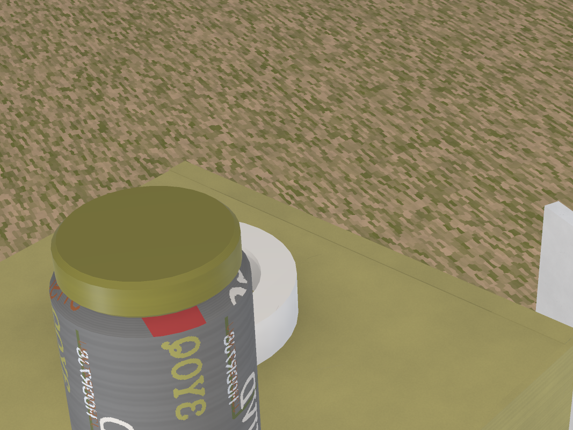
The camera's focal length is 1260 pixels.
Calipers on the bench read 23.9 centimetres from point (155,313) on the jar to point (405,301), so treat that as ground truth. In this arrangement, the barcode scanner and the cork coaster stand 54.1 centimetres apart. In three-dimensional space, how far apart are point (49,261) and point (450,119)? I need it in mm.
3319 millimeters
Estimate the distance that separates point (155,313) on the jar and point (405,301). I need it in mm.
239 millimeters
